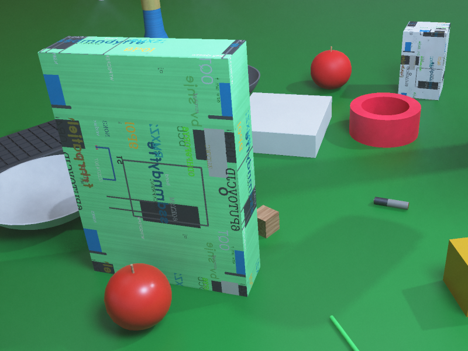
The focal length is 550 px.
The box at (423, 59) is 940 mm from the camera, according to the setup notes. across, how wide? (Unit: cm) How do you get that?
Depth = 94.0 cm (from the question)
Edges: (401, 57), (445, 61)
Span in pixels = √((445 - 401)² + (61 - 57)²) = 44 px
True span = depth · span in pixels / focal length = 94.0 · 44 / 550 = 7.5 cm
